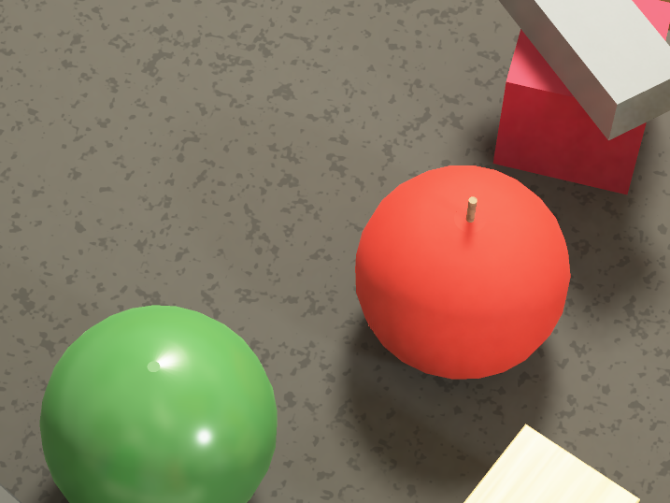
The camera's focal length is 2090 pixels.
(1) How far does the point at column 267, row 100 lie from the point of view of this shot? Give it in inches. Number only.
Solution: 28
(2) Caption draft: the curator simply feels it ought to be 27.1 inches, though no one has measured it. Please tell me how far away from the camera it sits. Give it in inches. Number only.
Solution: 28
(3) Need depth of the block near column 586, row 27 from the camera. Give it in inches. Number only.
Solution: 25.5
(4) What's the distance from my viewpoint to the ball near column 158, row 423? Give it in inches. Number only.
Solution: 22.5
